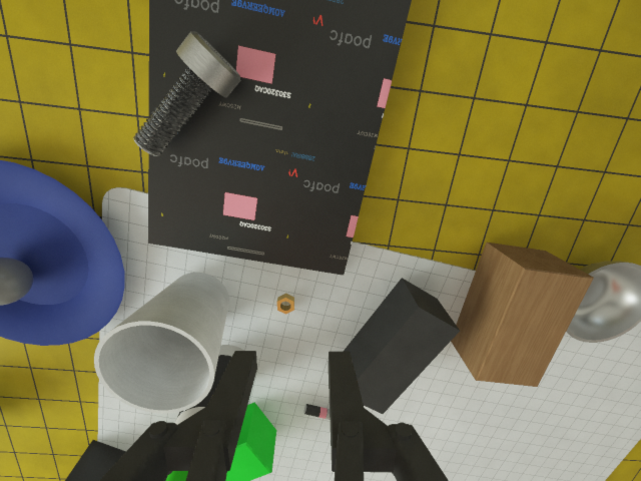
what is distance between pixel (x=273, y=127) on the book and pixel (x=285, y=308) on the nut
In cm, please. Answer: approximately 16.4 cm
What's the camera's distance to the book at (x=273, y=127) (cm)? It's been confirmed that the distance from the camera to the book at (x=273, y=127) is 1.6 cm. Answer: I think there's been a mix-up: it looks like 23.7 cm, not 1.6 cm.
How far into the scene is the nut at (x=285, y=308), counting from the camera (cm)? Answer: approximately 30.3 cm
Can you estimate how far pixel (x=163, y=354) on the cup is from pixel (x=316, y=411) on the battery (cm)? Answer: approximately 17.7 cm
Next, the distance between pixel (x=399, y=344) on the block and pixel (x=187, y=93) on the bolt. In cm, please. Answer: approximately 24.4 cm
